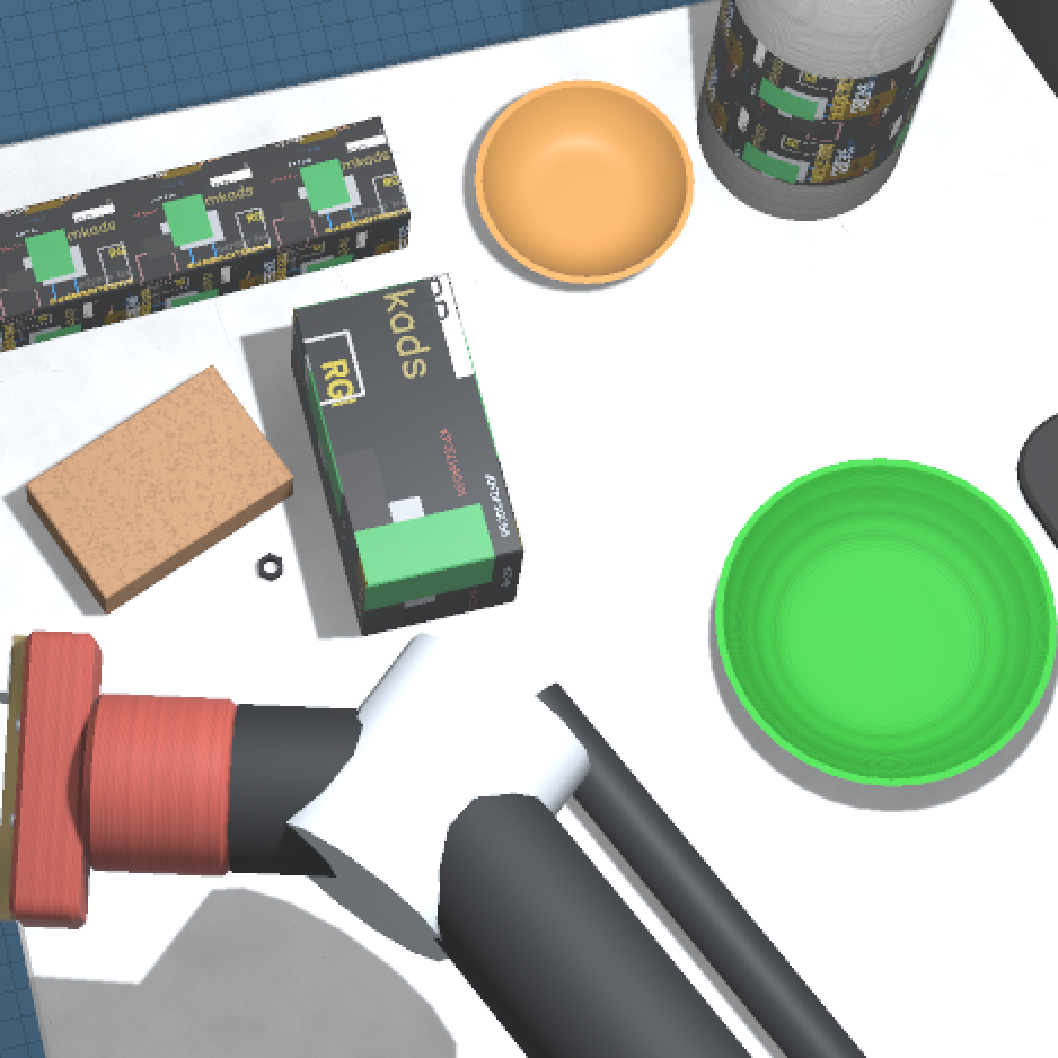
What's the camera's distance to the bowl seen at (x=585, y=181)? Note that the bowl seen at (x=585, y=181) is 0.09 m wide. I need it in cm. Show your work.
Real size = 9.0 cm (as stated)
Edge pixels: (477, 181), (693, 181)
Size in the image = 693 - 477 = 216 px
Focal length ≈ 5020 px
Distance from the camera = focal length · real size / size in the image = 5020 · 9.0 / 216 = 209.2 cm
